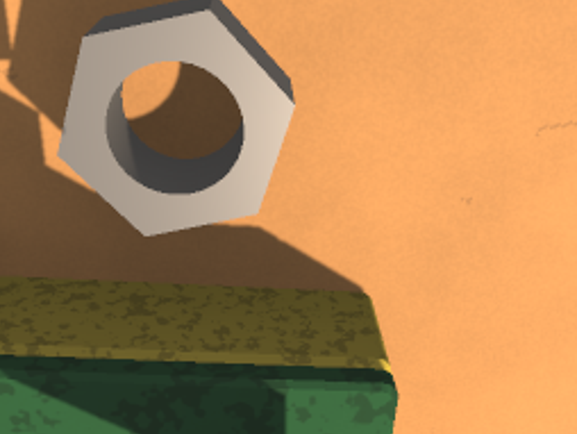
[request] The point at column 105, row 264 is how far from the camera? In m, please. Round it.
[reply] 0.15 m
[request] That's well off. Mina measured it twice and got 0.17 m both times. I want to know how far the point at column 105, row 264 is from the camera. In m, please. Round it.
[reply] 0.17 m
